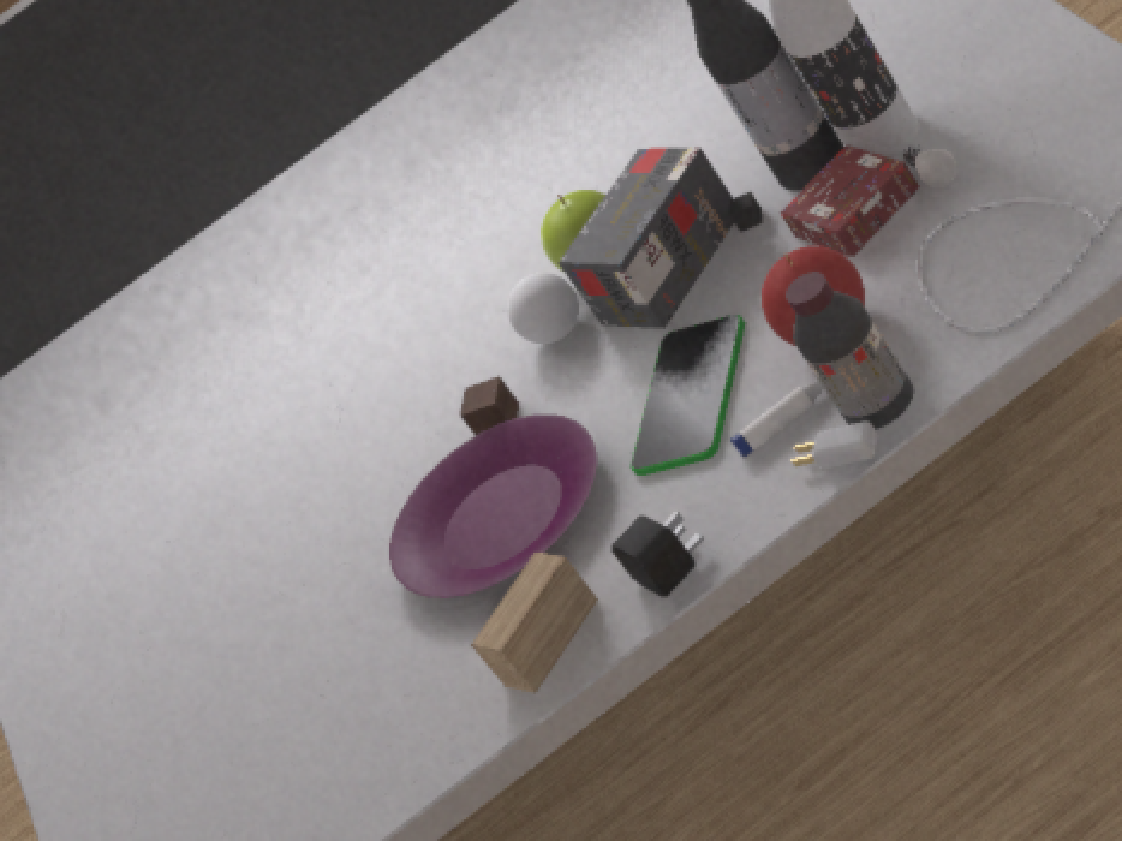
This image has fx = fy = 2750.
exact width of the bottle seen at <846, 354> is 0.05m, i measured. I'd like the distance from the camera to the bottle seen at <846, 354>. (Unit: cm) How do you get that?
Real span = 5.0 cm (given)
Opposite edges: (812, 370), (877, 329)
Span in the image = √((877 − 812)² + (370 − 329)²) = 77 px
Depth = focal length × real span / span in the image = 2750 × 5.0 / 77 = 178.6 cm
